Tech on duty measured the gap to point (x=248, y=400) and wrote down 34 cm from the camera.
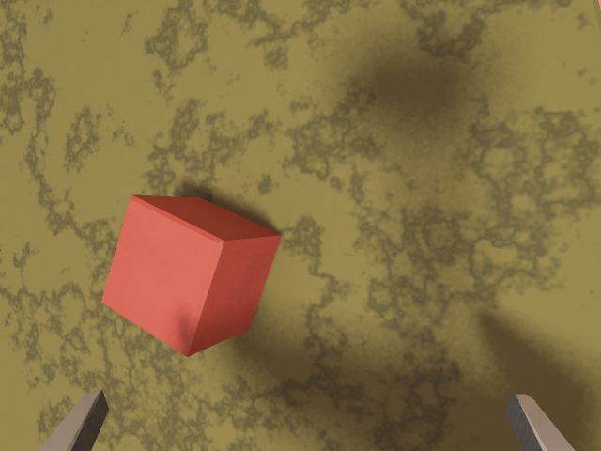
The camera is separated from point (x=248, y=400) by 34 cm.
